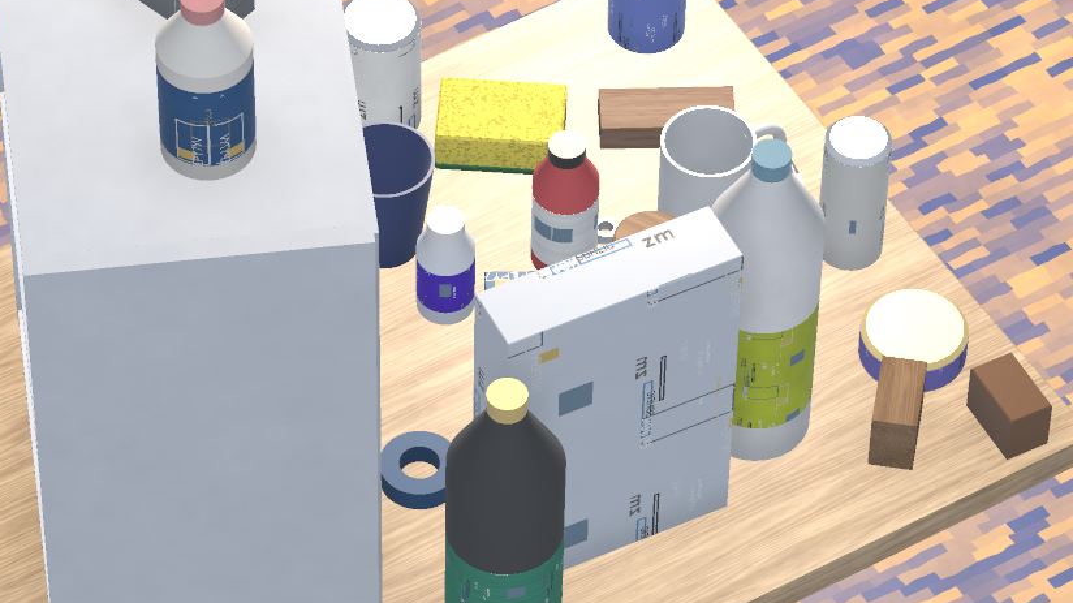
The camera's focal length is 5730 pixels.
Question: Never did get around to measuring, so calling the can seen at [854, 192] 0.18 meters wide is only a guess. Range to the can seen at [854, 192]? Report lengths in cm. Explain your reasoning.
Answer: Actual span ≈ 5.1 cm
Edges: (821, 190), (885, 196)
Span in the image = √((885 - 821)² + (196 - 190)²) = 64 px
Distance from the camera = focal length · actual span / span in the image = 5730 · 5.1 / 64 = 456.6 cm
